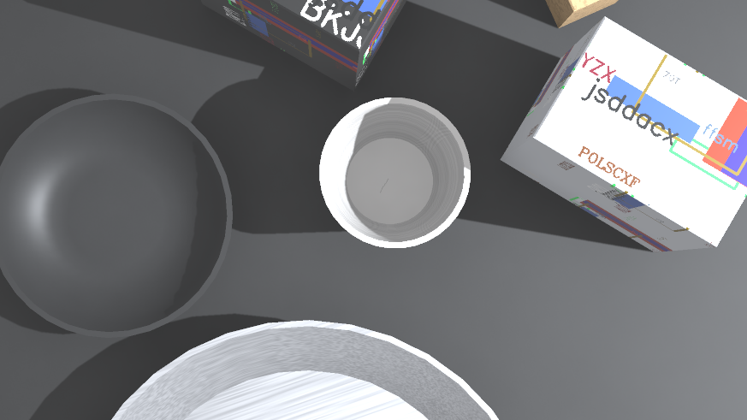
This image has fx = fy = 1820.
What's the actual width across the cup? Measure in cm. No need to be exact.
Maybe 7 centimetres.
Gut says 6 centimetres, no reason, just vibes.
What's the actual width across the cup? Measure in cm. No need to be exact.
The cup: about 7 centimetres.
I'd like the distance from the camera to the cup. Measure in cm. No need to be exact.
96 centimetres or so.
